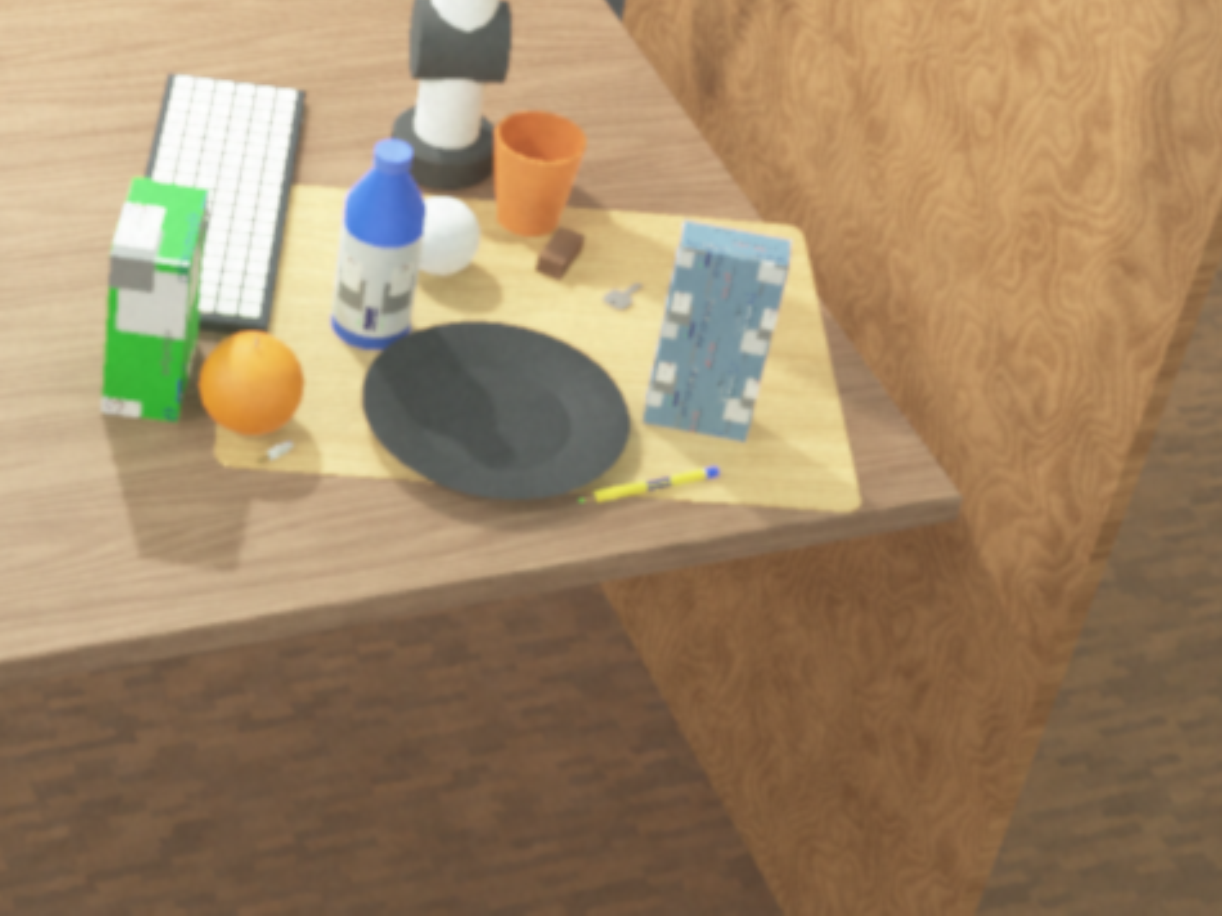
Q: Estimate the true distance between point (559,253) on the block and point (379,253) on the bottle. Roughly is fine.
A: 23 centimeters.
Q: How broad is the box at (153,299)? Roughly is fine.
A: 7 centimeters.
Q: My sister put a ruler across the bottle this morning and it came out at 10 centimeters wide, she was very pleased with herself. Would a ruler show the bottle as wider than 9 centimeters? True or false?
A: True.
